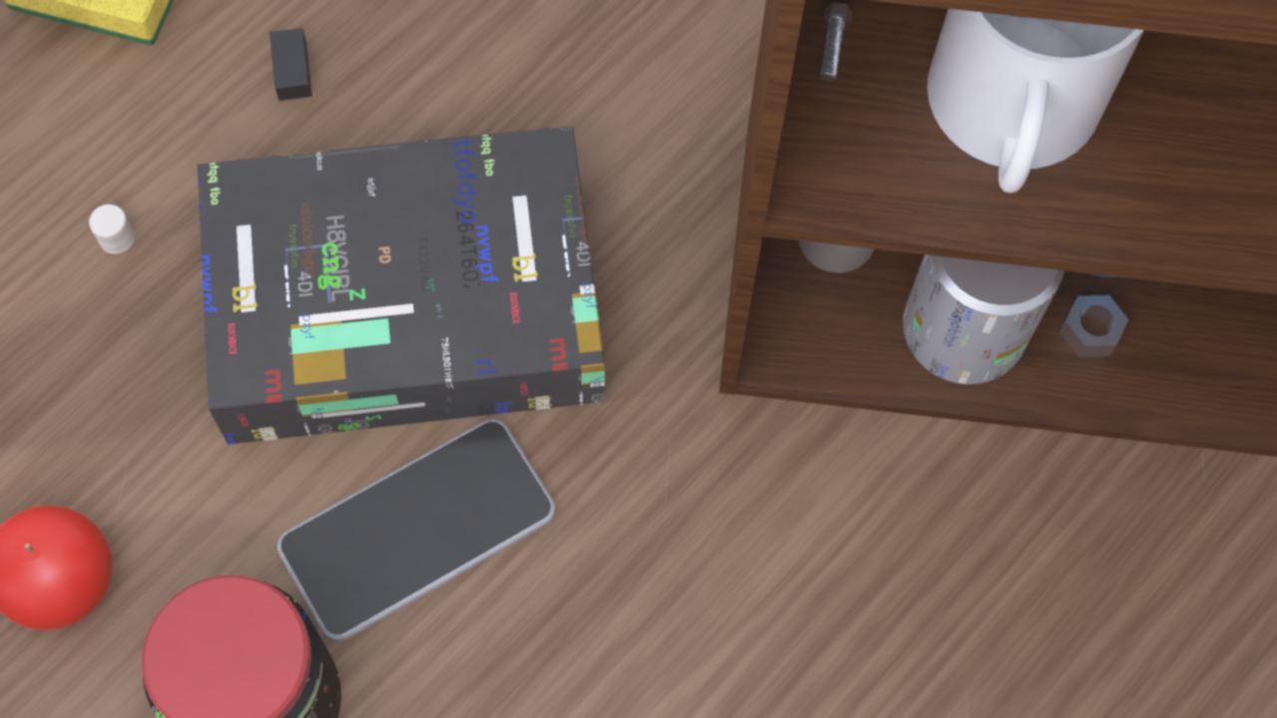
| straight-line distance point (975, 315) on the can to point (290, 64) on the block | 45.8 cm |
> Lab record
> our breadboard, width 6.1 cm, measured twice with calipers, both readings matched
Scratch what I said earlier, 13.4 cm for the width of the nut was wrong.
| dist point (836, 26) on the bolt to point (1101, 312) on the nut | 28.7 cm |
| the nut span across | 3.2 cm |
